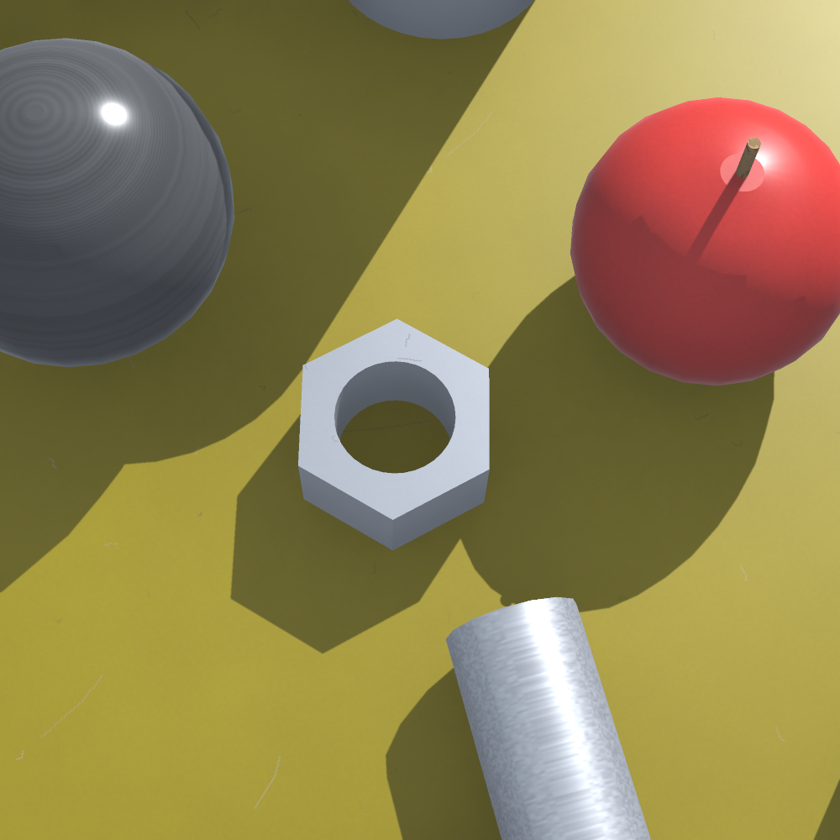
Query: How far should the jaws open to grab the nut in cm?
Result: 4 centimetres
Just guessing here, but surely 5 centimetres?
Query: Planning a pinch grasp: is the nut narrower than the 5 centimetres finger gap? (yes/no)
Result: yes
